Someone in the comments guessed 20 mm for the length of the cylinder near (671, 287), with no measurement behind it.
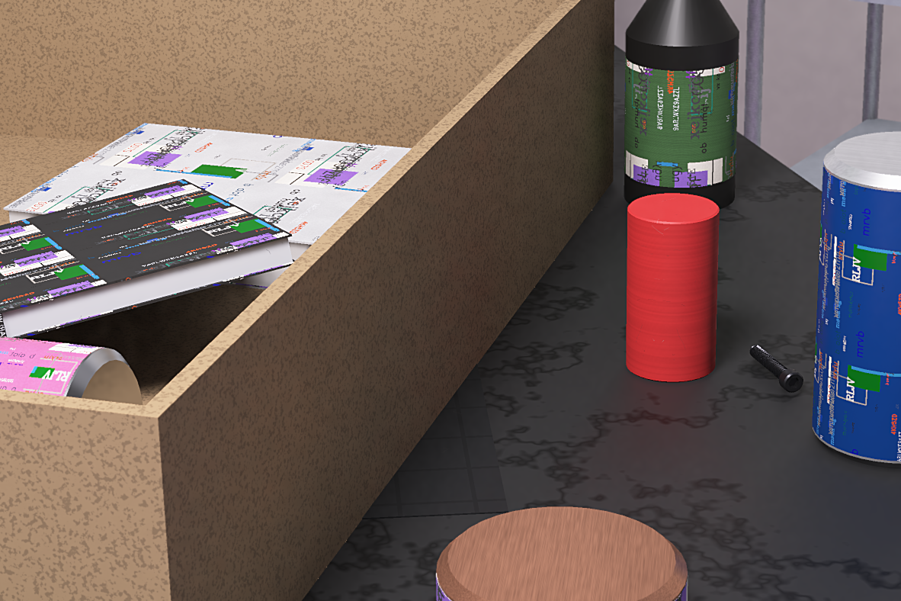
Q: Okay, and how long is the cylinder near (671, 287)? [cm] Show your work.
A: Distance ~ 99.1 cm
Opposite edges: (671, 382), (673, 193)
Size in pixels = sqrt((673 - 671)**2 + (382 - 193)**2) = 189 px
Focal length ~ 2270 px
True size = distance * size in pixels / focal length = 99.1 * 189 / 2270 = 8.3 cm
